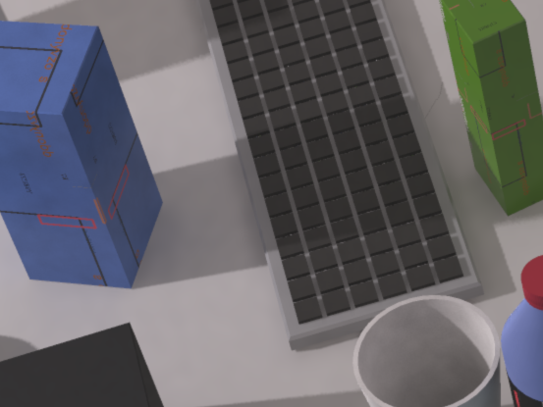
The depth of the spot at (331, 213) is 1.7 m.
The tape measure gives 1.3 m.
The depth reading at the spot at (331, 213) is 1.3 m.
